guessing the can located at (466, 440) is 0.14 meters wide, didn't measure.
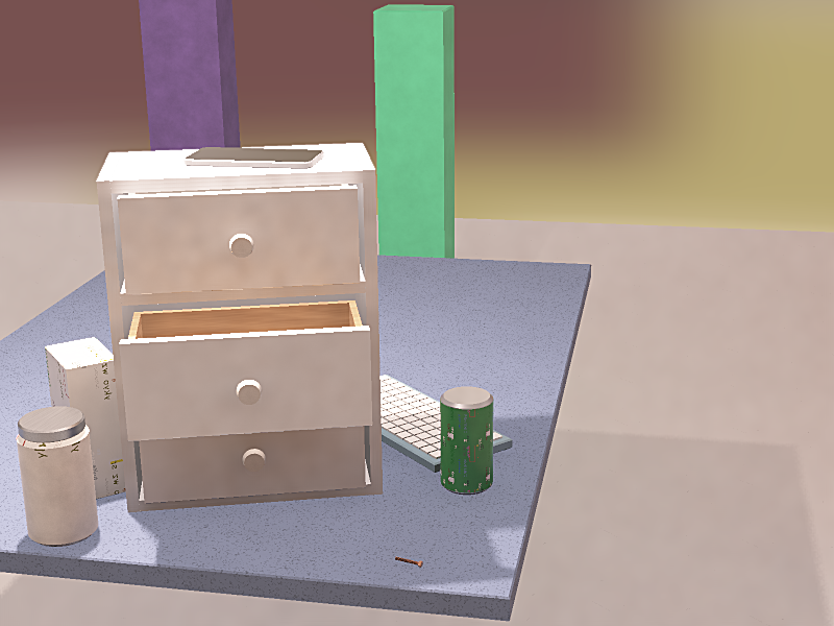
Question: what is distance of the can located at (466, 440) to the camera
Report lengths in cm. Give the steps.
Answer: Real span ≈ 6.4 cm
Endpoints: (440, 440), (492, 440)
Apparent span = 492 − 440 = 52 px
Focal length ≈ 1280 px
Depth = focal length × real span ÷ apparent span = 1280 × 6.4 ÷ 52 = 157.5 cm
